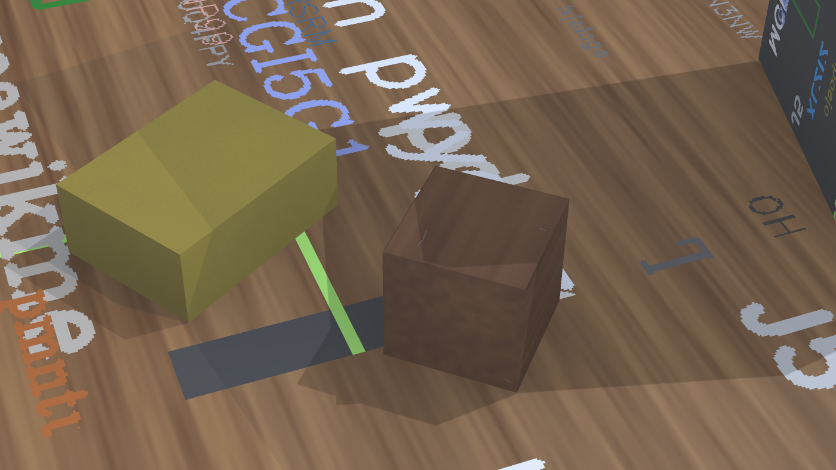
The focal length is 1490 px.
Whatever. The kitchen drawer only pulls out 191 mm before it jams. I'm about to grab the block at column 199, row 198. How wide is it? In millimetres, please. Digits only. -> 58
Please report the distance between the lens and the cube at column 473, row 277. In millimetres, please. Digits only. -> 299
